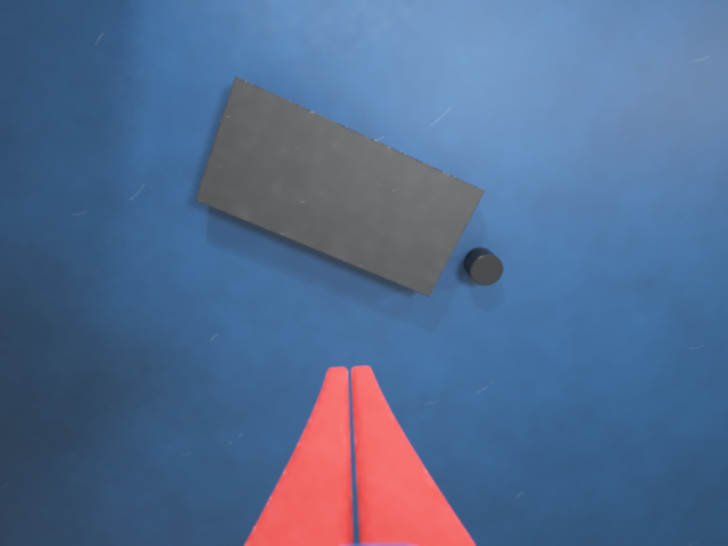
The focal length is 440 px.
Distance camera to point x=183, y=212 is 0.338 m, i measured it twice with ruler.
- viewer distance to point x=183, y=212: 0.338 m.
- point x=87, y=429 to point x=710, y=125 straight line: 0.574 m.
